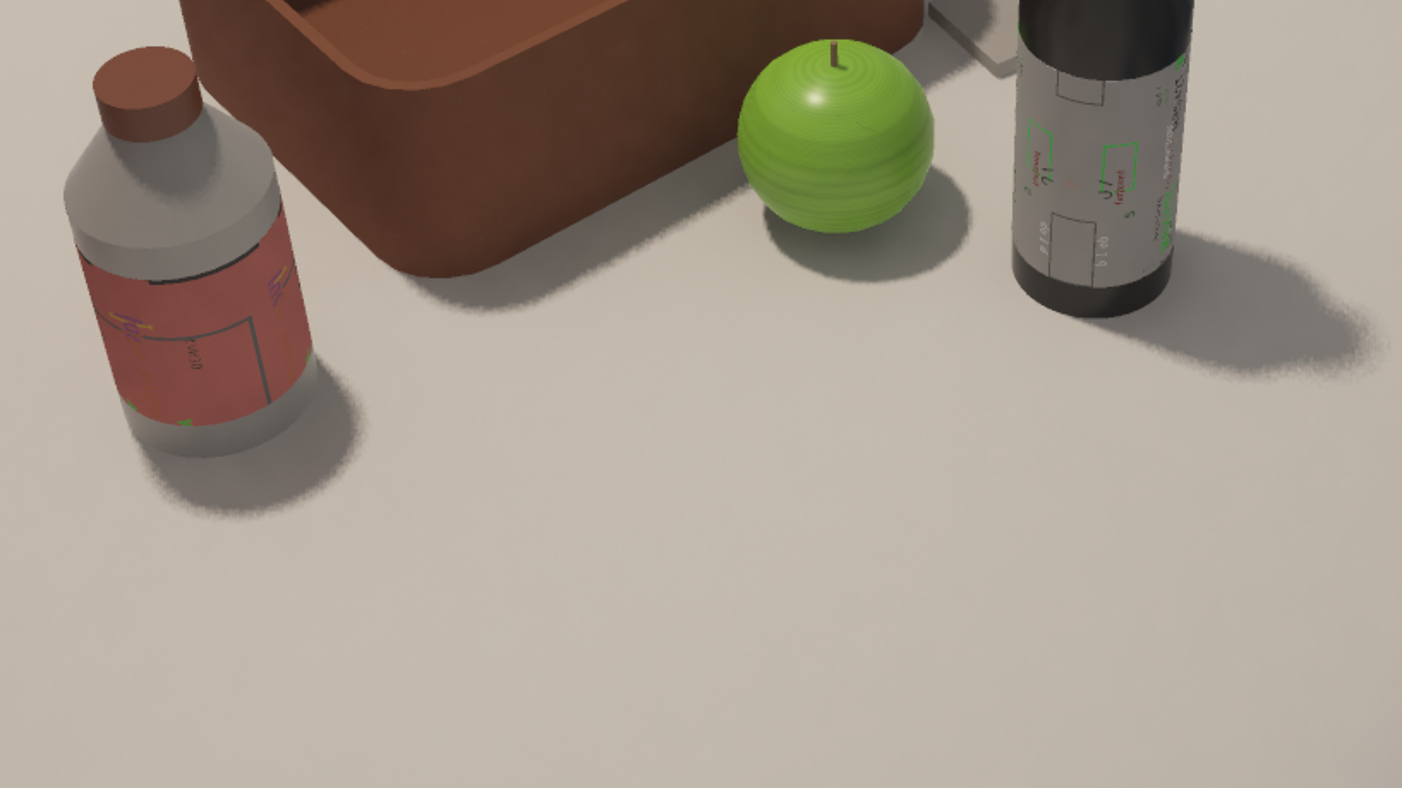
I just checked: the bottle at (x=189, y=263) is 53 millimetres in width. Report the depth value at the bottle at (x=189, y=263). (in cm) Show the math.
True size ≈ 5.3 cm (from the question)
Edge pixels: (86, 278), (285, 223)
Size in the image = √((285 − 86)² + (278 − 223)²) = 206 px
Focal length ≈ 2580 px
Depth = focal length × true size / size in the image = 2580 × 5.3 / 206 = 66.4 cm
